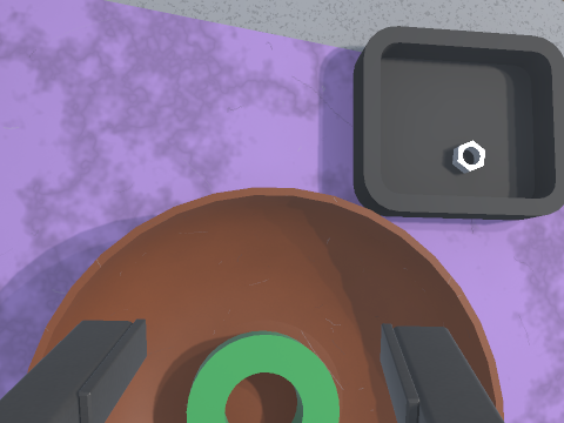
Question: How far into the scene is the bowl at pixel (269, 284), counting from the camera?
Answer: The depth at the bowl at pixel (269, 284) is 26.1 centimetres.

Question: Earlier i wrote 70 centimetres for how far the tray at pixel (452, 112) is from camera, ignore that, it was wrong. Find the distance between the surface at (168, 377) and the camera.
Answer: Along the camera's viewing axis, the surface at (168, 377) is 25.4 centimetres out.

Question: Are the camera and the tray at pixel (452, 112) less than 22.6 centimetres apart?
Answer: Nope.

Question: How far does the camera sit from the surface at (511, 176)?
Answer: The surface at (511, 176) sits 28.3 centimetres from the camera.

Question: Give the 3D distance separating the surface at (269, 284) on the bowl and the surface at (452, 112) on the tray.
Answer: Taking depth into account, the surface at (269, 284) on the bowl and the surface at (452, 112) on the tray are 12.2 centimetres apart.

